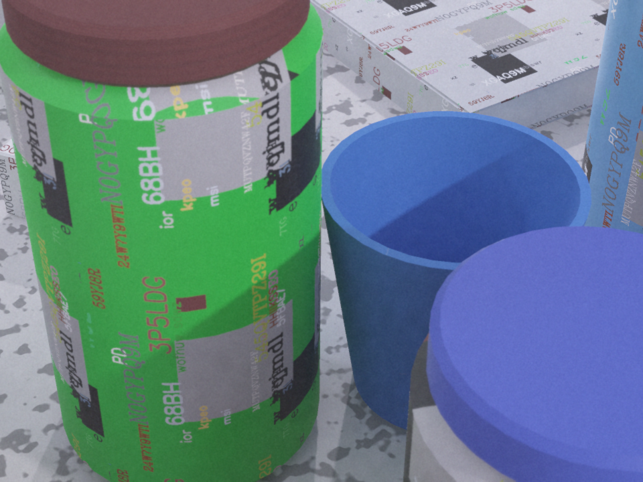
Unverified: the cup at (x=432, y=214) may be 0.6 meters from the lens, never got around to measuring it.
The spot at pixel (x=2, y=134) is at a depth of 0.498 meters.
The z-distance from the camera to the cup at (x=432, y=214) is 0.389 meters.
